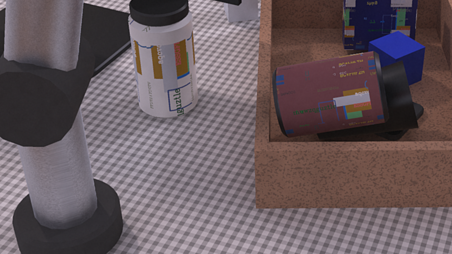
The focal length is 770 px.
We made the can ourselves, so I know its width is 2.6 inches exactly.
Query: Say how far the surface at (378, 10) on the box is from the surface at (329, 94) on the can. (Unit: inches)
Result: 10.1 inches
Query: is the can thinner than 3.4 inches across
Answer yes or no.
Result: yes
